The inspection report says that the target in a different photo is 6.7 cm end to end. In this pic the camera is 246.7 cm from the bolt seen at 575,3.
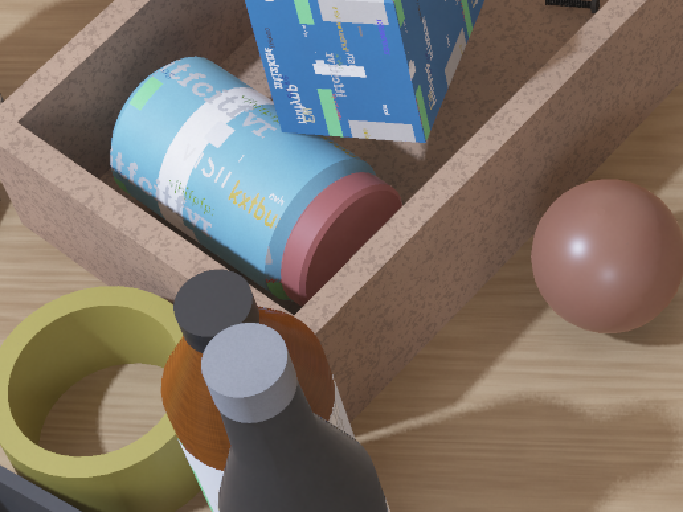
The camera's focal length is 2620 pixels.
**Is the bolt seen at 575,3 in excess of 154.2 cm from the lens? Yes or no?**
Yes

